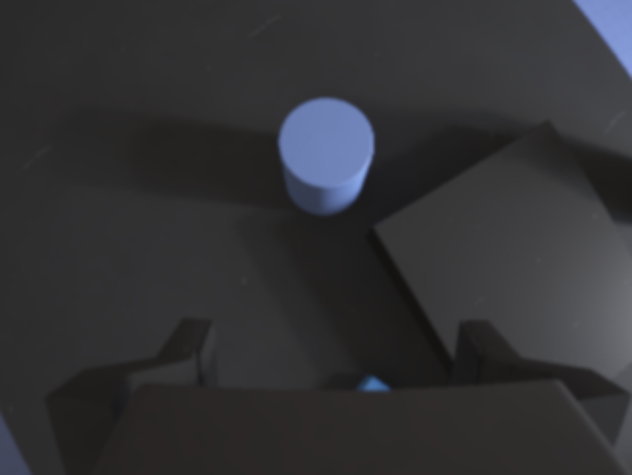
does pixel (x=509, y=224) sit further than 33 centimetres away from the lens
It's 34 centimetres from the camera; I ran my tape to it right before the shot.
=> Yep.
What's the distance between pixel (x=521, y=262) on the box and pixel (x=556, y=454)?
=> About 28 centimetres.
